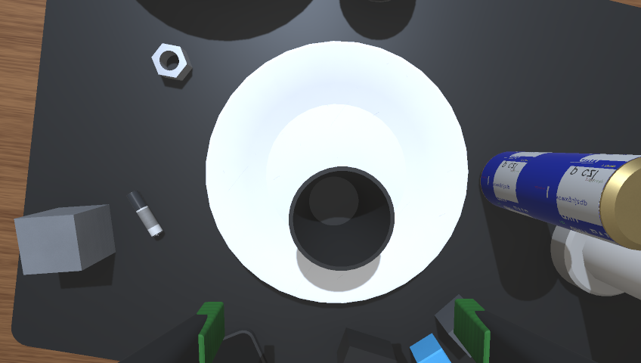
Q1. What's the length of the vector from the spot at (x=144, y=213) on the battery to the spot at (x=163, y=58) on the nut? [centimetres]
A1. 13.7 cm

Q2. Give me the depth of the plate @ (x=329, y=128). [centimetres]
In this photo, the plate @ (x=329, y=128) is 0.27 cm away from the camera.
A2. That 0.27 cm doesn't fit this picture. I'd estimate 29.3 cm.

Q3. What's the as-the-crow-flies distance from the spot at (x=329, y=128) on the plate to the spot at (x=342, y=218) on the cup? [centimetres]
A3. 8.3 cm

